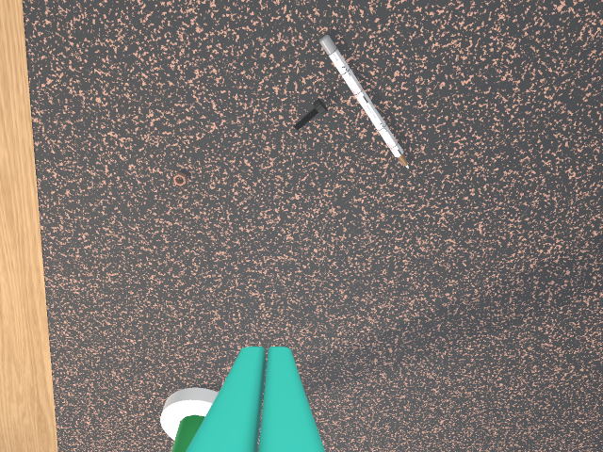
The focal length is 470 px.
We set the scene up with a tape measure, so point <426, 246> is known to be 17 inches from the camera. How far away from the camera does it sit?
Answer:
17 inches.
